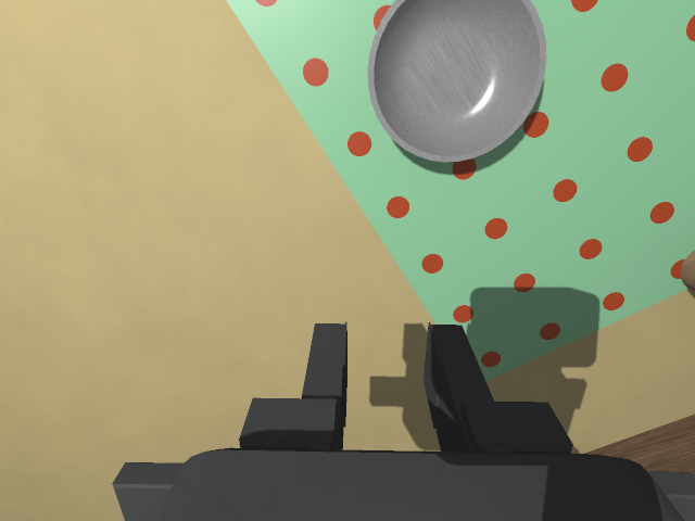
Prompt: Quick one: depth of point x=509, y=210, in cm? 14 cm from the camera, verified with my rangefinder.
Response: The distance from the camera to point x=509, y=210 is 14cm.

